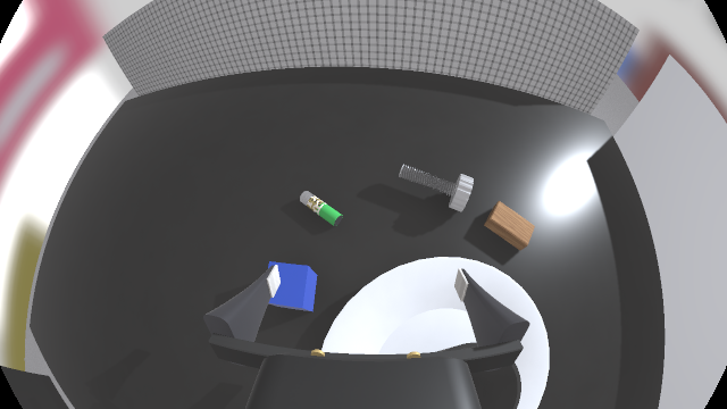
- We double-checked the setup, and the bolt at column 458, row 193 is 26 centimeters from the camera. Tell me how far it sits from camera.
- The depth is 26 centimeters.
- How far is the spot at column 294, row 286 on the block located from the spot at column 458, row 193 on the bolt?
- I get 19.5 centimeters.
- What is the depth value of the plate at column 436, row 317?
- It's 22.7 centimeters away.
